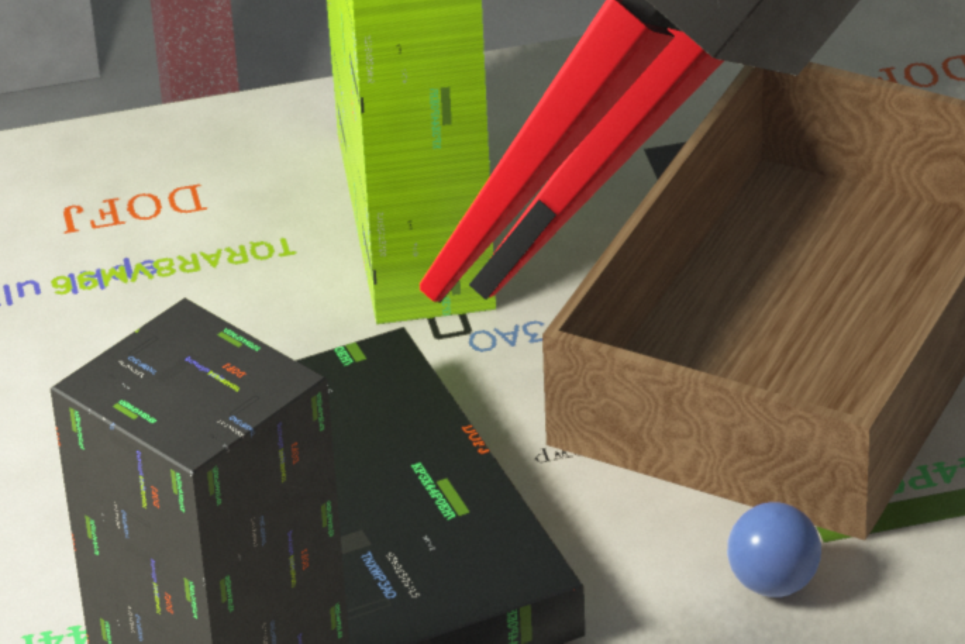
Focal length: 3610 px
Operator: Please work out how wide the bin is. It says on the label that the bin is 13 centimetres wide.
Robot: 13 centimetres
